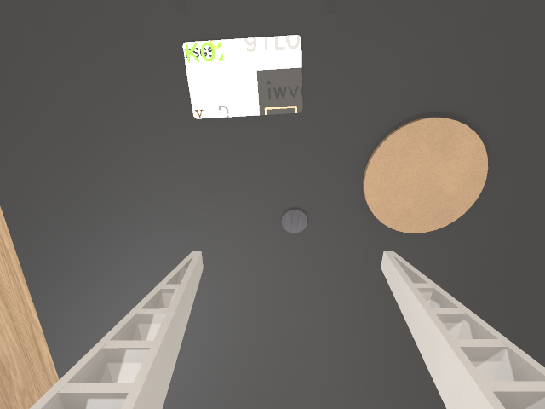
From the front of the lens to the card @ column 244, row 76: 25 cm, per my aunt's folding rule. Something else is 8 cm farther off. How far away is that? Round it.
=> 33 cm.
